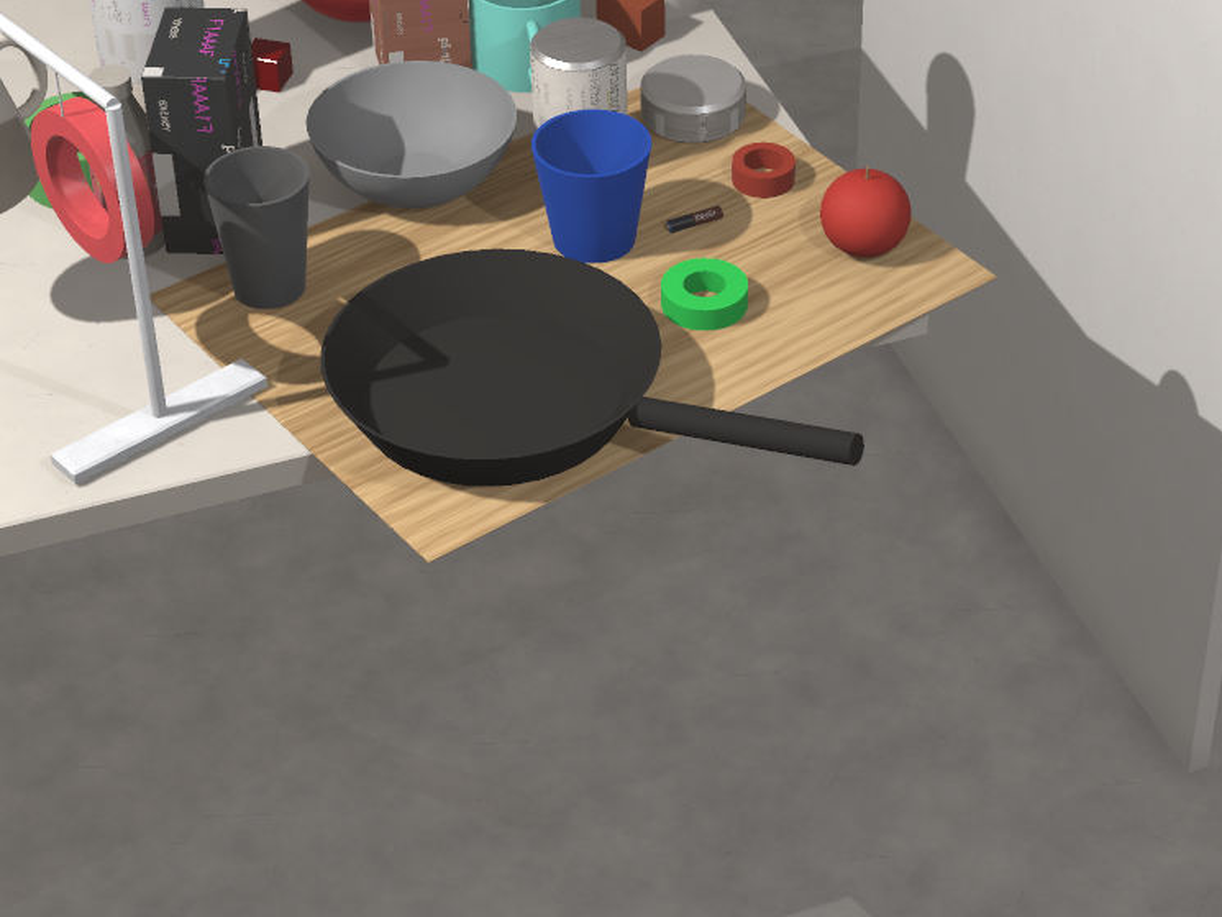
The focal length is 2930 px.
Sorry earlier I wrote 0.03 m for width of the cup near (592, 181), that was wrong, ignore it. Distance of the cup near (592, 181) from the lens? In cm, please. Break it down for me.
Actual size ≈ 7.7 cm
Edges: (540, 187), (643, 187)
Apparent size = 643 - 540 = 103 px
Distance from the camera = focal length * actual size / apparent size = 2930 * 7.7 / 103 = 219.0 cm
